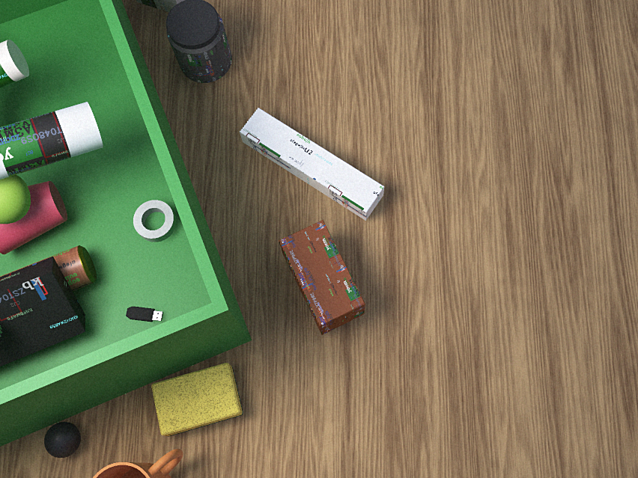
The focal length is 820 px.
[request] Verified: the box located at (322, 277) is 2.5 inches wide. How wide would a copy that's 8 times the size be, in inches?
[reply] 20 inches.
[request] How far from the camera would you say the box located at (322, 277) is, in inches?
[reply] Roughly 39.9 inches.
